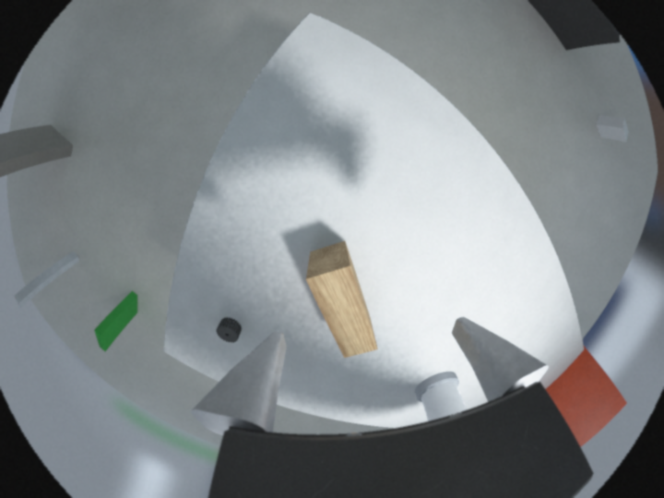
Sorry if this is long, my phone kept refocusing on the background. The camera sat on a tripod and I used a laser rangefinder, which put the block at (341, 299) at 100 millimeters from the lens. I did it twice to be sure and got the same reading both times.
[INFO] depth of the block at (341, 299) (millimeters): 100
